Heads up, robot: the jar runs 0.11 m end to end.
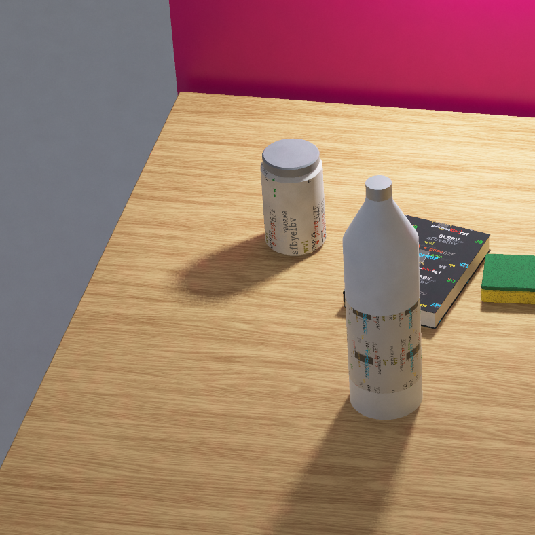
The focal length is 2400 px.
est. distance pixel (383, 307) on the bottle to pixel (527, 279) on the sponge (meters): 0.24
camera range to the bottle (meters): 1.99
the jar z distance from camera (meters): 2.21
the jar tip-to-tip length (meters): 0.11
